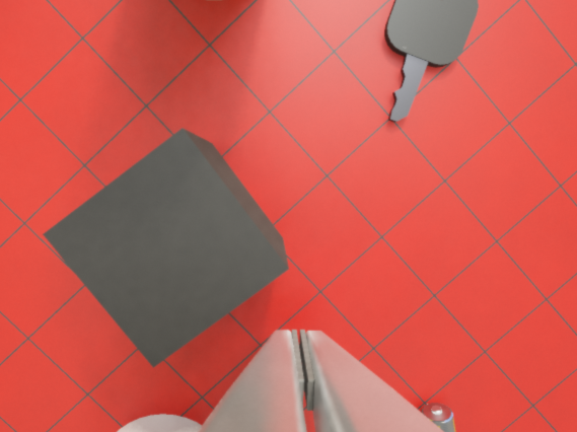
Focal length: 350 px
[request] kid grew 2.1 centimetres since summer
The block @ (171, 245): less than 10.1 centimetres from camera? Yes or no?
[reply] Yes
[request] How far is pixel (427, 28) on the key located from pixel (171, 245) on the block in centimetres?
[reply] 10.6
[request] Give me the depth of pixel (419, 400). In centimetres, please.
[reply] 13.5
